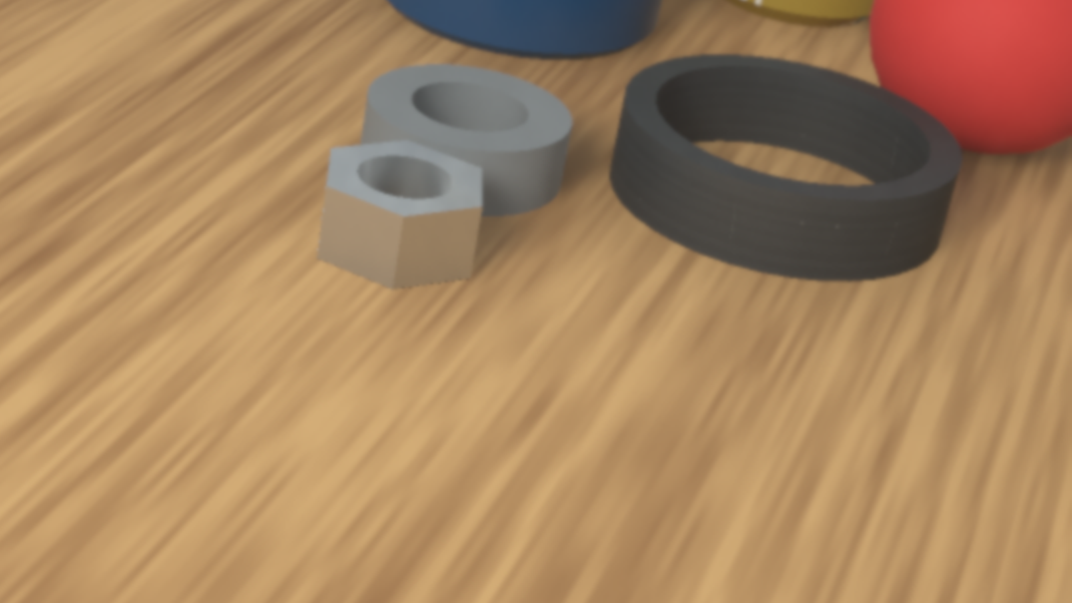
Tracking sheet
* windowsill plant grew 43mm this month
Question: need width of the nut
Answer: 38mm

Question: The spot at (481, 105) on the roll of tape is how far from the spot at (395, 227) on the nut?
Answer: 92mm

